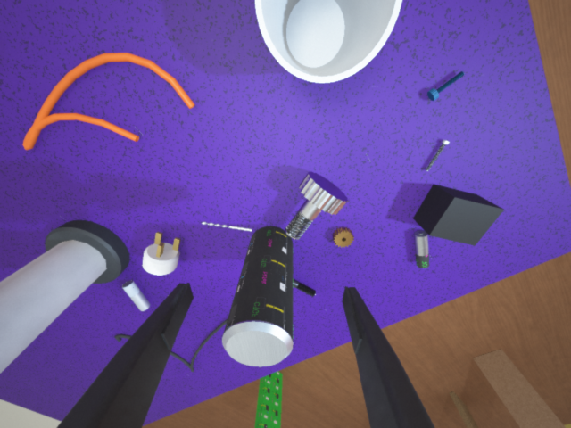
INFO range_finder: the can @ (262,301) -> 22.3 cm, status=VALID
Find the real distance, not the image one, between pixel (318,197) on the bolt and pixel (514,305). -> about 308.2 cm
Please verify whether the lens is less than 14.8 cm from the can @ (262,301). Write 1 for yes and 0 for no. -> 0
